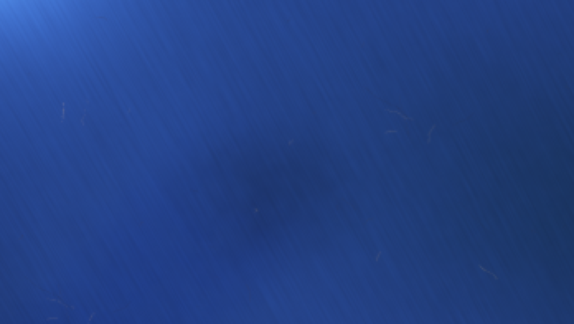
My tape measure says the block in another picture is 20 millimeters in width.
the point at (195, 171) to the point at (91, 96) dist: 63 millimeters.
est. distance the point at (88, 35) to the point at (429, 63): 169 millimeters.
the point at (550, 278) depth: 263 millimeters.
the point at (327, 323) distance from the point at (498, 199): 106 millimeters.
